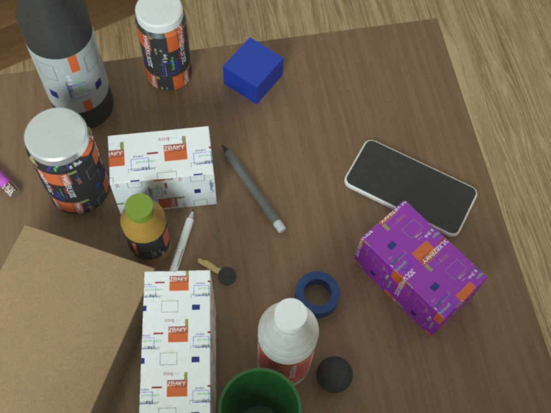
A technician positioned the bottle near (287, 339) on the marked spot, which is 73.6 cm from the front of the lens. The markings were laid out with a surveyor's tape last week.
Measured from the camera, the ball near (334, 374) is 83.1 cm away.
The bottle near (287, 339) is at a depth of 73.6 cm.
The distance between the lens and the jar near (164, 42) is 92.9 cm.
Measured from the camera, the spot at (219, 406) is 74 cm away.
